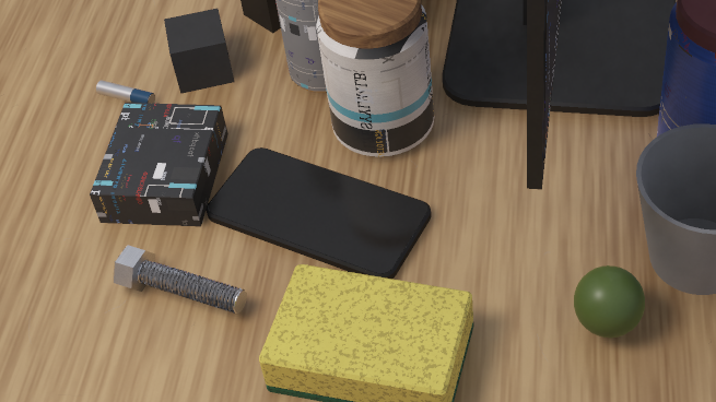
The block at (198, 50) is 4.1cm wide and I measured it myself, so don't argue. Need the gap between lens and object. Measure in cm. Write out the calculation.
True size ~ 4.1 cm (your figure)
Edge pixels: (170, 57), (226, 44)
Apparent size = sqrt((226 - 170)**2 + (57 - 44)**2) = 57 px
Focal length ~ 1230 px
Depth = focal length * true size / apparent size = 1230 * 4.1 / 57 = 88.5 cm
